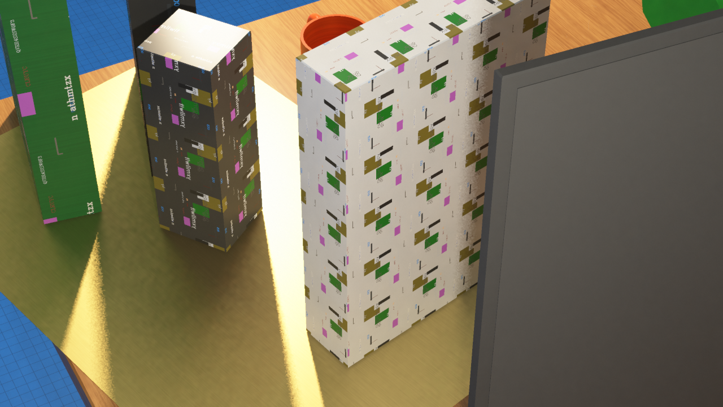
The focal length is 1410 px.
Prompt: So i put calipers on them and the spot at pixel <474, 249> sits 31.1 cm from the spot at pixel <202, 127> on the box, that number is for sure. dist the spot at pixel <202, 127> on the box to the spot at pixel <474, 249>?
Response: 31.1 cm

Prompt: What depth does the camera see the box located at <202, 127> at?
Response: 145.5 cm

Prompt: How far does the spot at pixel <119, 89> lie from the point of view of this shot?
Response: 178.4 cm

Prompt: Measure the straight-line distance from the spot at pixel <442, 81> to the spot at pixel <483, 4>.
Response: 8.2 cm

